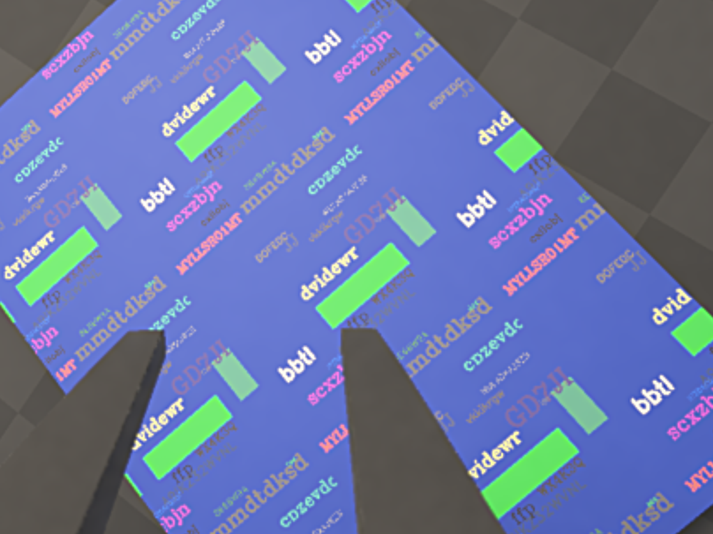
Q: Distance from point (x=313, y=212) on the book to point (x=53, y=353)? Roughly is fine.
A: approx. 0.1 meters
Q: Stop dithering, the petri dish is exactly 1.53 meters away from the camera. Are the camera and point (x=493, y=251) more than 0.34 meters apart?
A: no
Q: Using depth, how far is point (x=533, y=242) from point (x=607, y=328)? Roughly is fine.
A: approx. 0.03 meters
